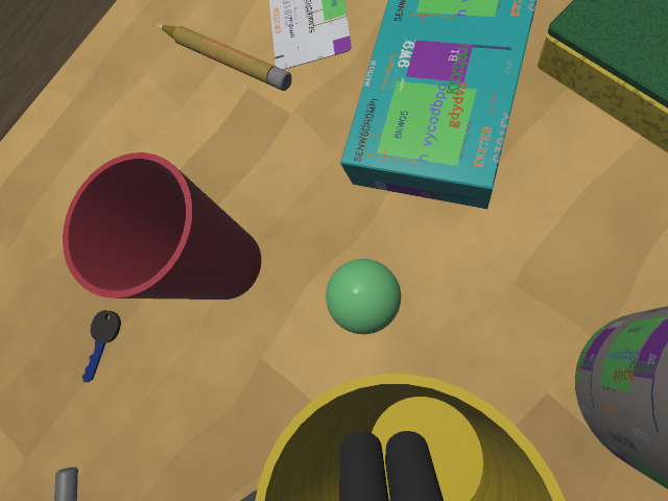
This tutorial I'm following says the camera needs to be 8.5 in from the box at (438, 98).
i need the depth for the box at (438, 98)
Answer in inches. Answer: 9.1 in
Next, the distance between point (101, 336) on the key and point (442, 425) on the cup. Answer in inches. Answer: 8.7 in
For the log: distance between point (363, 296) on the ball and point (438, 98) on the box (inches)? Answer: 4.4 in
